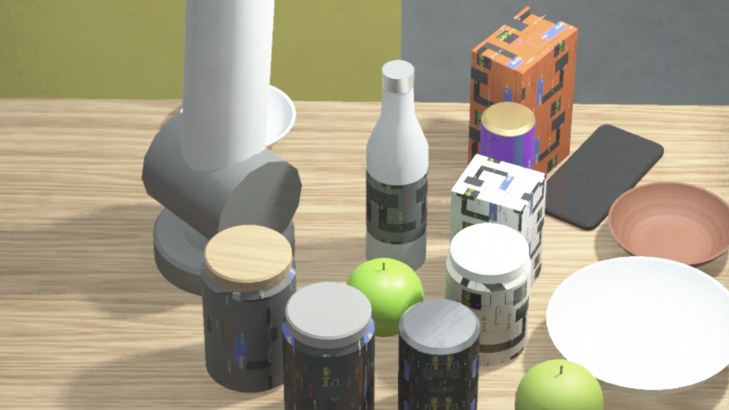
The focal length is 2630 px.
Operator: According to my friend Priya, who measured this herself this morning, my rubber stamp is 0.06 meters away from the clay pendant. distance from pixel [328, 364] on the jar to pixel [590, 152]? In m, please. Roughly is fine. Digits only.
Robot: 0.5
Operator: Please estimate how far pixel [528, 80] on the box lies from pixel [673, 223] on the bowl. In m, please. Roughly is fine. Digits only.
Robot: 0.2
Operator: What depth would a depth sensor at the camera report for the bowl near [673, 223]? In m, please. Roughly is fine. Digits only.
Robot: 2.7
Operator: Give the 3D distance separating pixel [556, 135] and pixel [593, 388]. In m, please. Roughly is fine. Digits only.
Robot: 0.4
